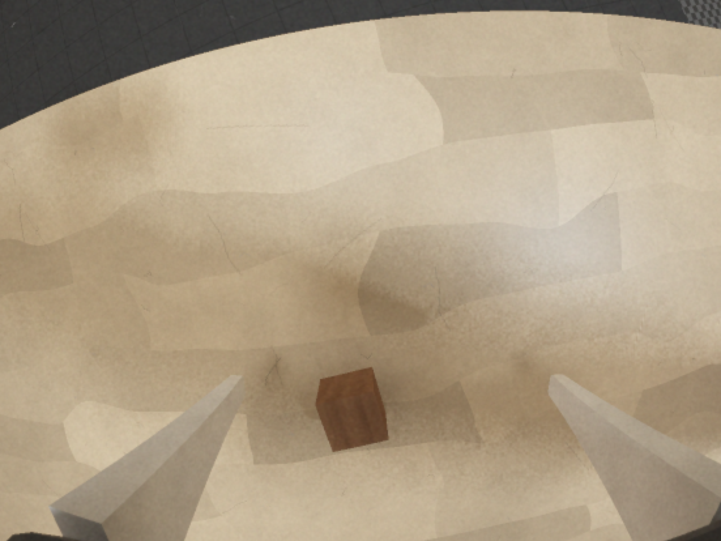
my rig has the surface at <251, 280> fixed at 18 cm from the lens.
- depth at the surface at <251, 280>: 18 cm
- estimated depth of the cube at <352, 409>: 16.5 cm
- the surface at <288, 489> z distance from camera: 20.2 cm
